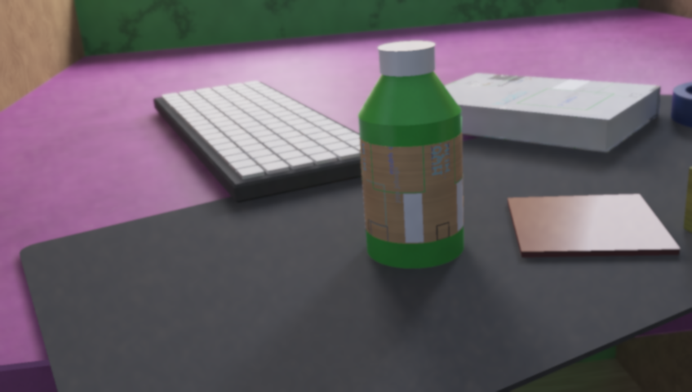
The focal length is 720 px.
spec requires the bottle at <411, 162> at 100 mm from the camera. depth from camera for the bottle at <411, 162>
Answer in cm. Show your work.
Physical size ≈ 5.4 cm
Edges: (361, 156), (462, 153)
Size in the image = √((462 - 361)² + (156 - 153)²) = 101 px
Depth = focal length × physical size / size in the image = 720 × 5.4 / 101 = 38.5 cm
